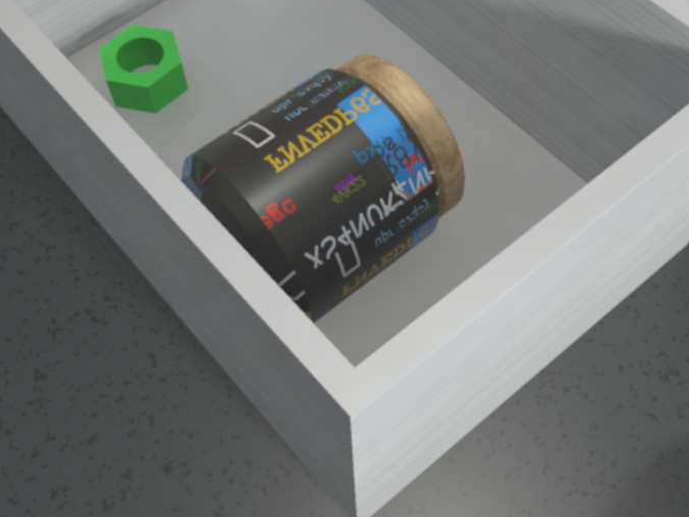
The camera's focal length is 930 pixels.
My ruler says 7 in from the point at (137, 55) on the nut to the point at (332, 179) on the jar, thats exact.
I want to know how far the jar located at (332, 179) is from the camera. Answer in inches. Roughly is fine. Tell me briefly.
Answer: 13 in.
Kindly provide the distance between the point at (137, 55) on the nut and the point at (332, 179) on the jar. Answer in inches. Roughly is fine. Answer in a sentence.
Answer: The stated value is 7 in.
